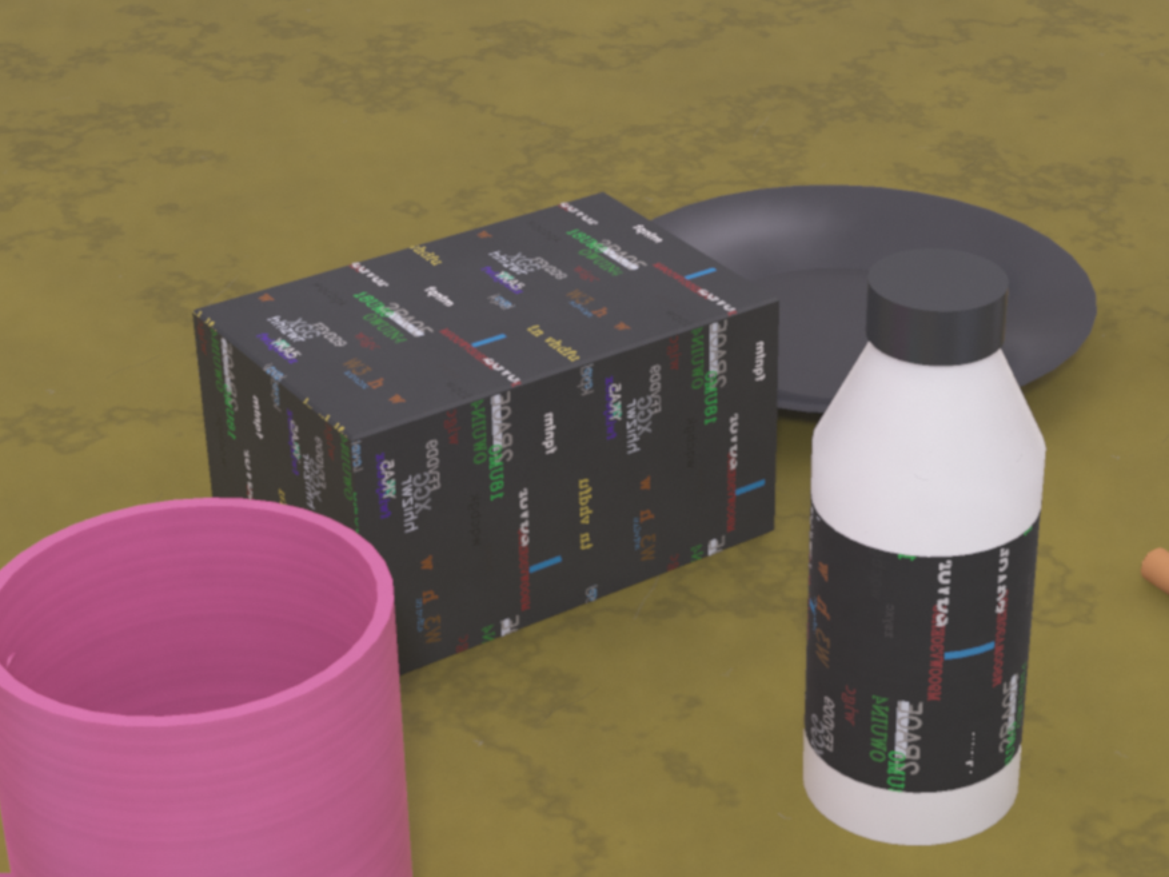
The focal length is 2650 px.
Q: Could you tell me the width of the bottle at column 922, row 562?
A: about 5 cm
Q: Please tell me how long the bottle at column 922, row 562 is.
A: about 13.8 cm
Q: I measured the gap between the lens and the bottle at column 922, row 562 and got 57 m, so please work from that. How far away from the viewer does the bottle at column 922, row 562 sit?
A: That 57 m doesn't fit this picture. I'd estimate 57 cm.
